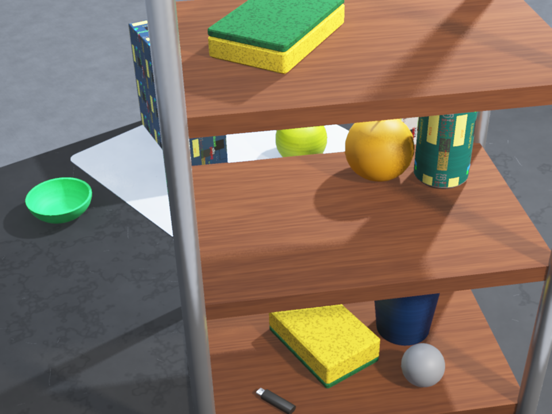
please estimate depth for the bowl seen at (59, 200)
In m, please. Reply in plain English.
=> The distance from the camera to the bowl seen at (59, 200) is 1.115 m.
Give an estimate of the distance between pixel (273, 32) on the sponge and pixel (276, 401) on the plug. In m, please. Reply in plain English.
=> Measured in 3D, the distance from pixel (273, 32) on the sponge to pixel (276, 401) on the plug is 0.368 m.
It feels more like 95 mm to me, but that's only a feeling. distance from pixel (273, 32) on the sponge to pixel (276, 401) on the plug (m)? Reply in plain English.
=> Straight-line distance, pixel (273, 32) on the sponge to pixel (276, 401) on the plug: 0.368 m.
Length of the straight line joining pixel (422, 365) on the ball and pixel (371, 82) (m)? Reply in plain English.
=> A string stretched from pixel (422, 365) on the ball to pixel (371, 82) would measure 0.319 m.
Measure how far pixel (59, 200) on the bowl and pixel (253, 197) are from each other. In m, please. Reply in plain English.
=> Going straight from pixel (59, 200) on the bowl to pixel (253, 197) covers 0.421 m.
